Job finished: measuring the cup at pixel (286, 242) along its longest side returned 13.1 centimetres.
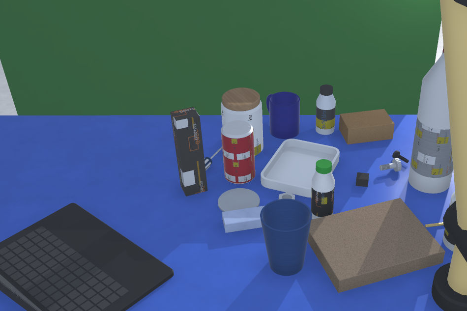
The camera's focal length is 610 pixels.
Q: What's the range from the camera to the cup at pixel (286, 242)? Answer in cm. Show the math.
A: Actual size ≈ 13.1 cm (given)
Endpoints: (276, 272), (288, 199)
Apparent size = √((288 − 276)² + (272 − 199)²) = 74 px
Depth = focal length × actual size / apparent size = 610 × 13.1 / 74 = 108.0 cm
